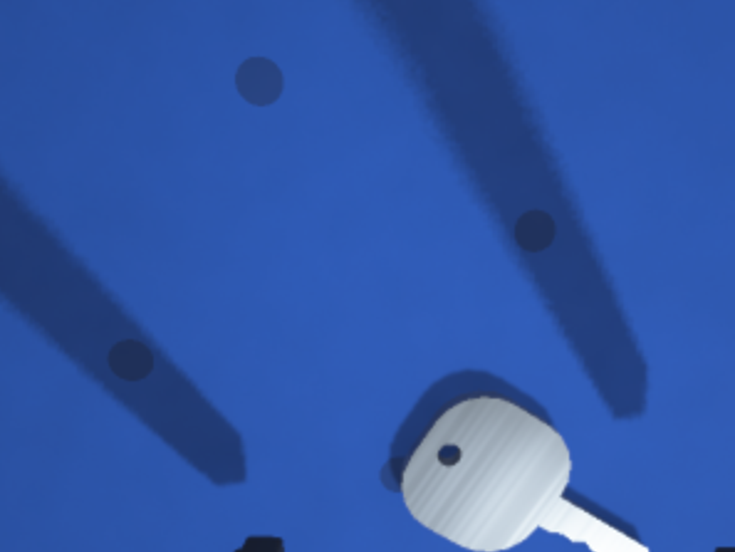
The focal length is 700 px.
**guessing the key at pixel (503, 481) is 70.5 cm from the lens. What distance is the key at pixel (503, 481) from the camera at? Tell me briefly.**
Looks like 11.1 cm.

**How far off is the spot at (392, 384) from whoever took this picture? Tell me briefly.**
11.1 cm.

